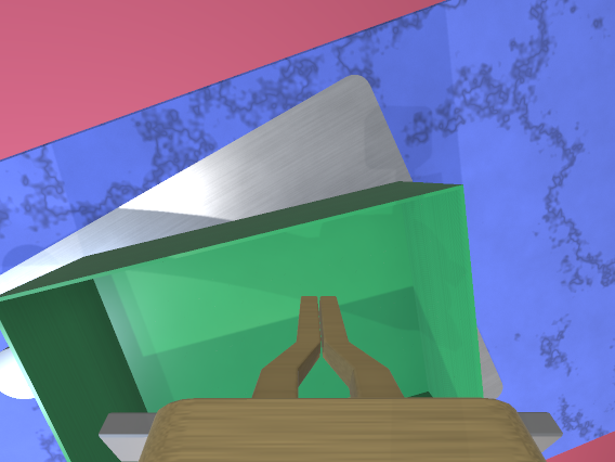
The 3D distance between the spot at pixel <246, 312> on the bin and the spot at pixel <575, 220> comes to 33.3cm.
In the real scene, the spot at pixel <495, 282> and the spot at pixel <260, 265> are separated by 23.4cm, point to point.
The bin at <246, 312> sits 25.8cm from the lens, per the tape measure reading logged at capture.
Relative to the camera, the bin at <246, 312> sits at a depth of 25.8cm.
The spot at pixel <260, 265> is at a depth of 25.1cm.
